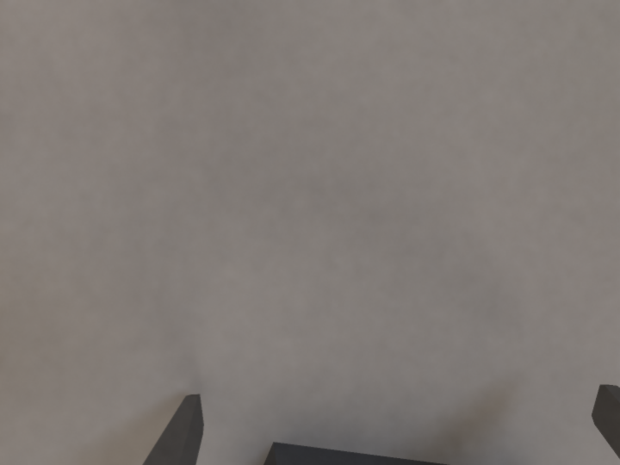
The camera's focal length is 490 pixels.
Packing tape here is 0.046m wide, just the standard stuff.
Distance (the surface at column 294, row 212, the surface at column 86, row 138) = 0.039m
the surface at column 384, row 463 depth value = 0.126m
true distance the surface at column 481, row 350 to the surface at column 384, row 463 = 0.039m
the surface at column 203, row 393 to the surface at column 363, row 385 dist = 0.038m
